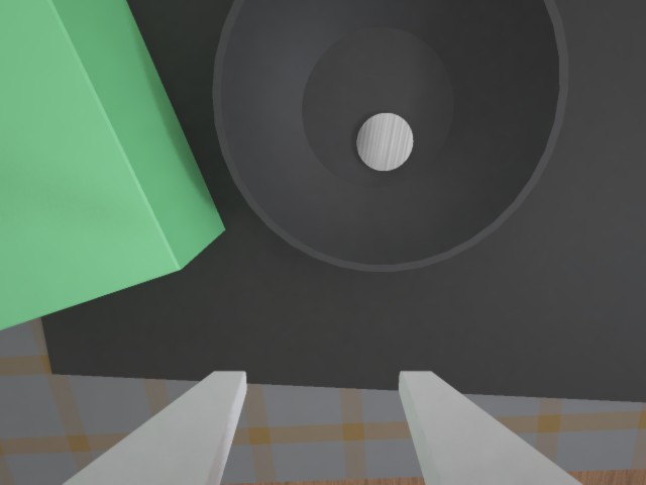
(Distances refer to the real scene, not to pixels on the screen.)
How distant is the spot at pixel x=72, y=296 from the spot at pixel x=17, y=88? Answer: 70 millimeters.
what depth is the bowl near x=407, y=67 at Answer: 162 millimeters.
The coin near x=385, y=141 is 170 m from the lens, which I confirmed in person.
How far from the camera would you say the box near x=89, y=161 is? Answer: 124 millimeters.
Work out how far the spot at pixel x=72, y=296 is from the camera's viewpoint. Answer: 138 millimeters.
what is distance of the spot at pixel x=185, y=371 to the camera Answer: 213 millimeters.
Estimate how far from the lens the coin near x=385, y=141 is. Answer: I think there's been a mix-up: it looks like 169 millimeters, not 170 m.
